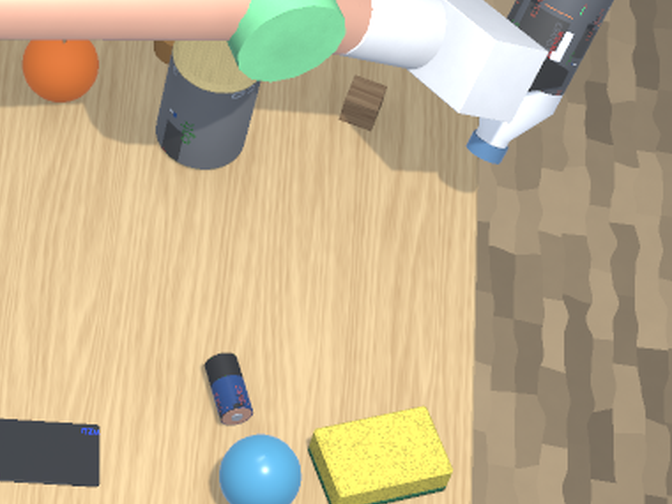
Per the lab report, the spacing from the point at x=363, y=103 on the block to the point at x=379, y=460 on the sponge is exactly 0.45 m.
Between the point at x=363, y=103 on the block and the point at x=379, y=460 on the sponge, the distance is 0.45 m.
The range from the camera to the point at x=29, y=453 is 2.65 m.
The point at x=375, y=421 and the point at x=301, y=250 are 0.24 m apart.
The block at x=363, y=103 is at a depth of 2.94 m.
